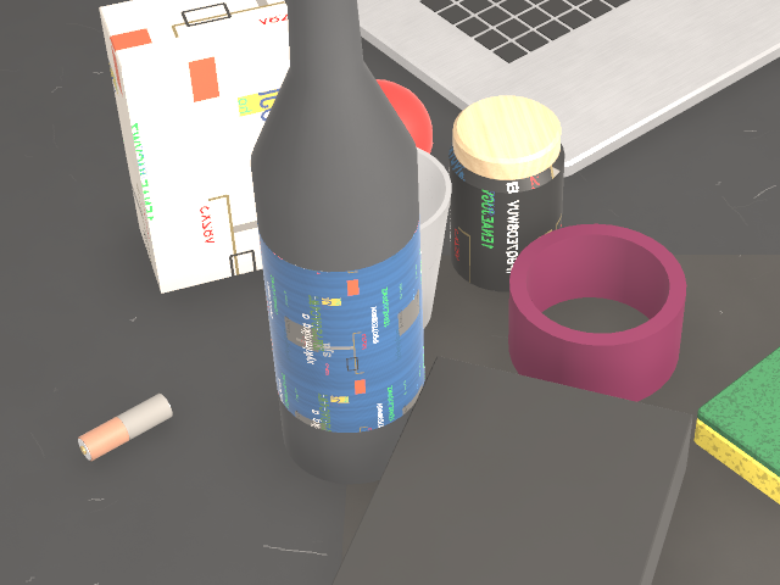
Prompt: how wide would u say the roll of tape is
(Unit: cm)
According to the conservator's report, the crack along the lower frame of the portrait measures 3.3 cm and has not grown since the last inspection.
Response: 9.1

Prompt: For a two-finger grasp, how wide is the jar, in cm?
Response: 6.1

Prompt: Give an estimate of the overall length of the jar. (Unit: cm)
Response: 11

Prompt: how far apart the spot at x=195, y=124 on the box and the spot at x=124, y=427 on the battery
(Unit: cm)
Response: 16.5

